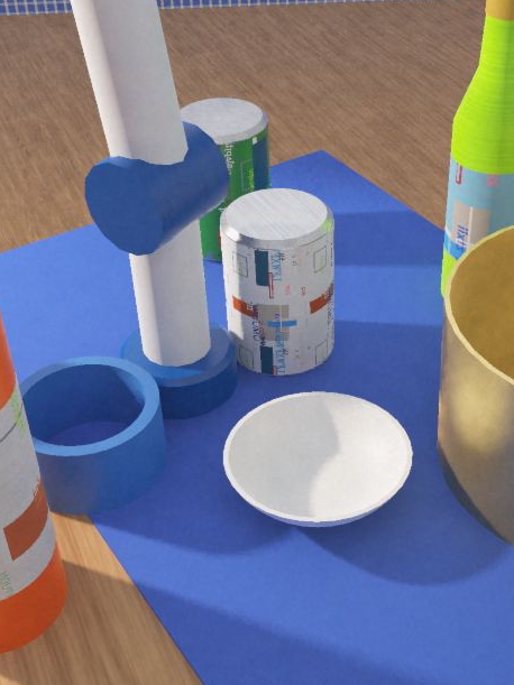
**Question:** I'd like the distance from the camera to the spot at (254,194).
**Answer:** The spot at (254,194) sits about 0.705 meters away.

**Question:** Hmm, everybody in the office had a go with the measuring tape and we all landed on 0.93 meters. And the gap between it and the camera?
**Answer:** The stated value is 0.93 meters.

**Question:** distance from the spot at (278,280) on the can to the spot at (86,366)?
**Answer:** It comes to 0.175 meters.

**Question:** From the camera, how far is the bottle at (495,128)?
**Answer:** 0.906 meters.

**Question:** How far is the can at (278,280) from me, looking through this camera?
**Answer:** 0.886 meters from the camera.

